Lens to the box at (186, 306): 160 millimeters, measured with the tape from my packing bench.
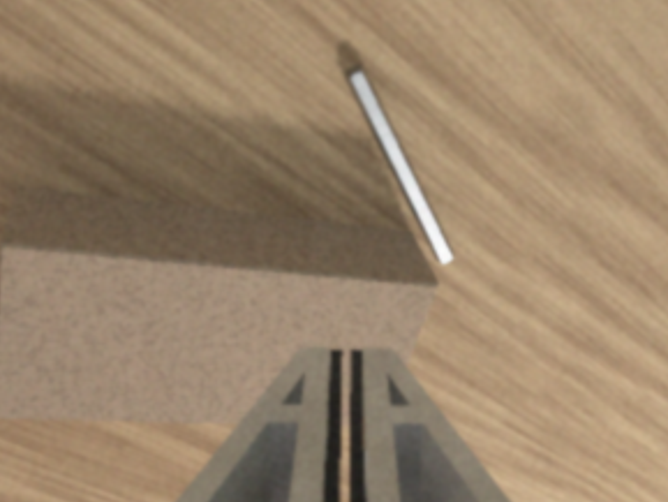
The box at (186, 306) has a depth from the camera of 160 millimeters.
